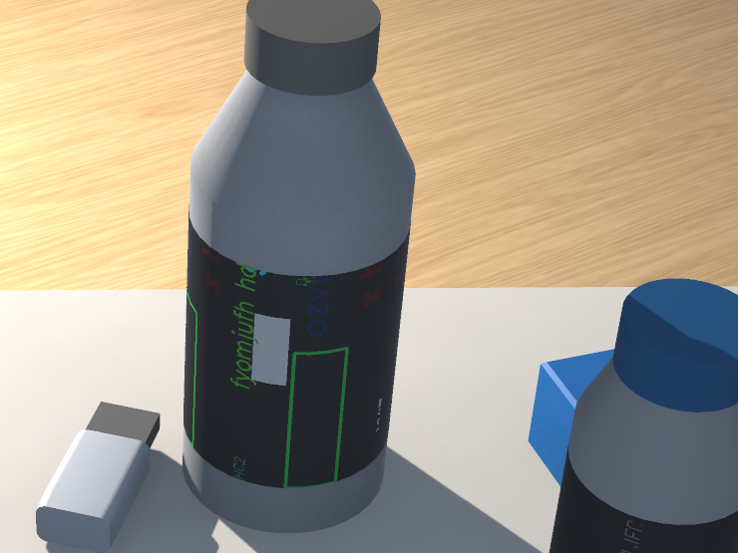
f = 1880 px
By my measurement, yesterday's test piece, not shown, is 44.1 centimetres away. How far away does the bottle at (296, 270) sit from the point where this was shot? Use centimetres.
42.6 centimetres
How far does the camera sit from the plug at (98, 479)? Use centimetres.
46.5 centimetres
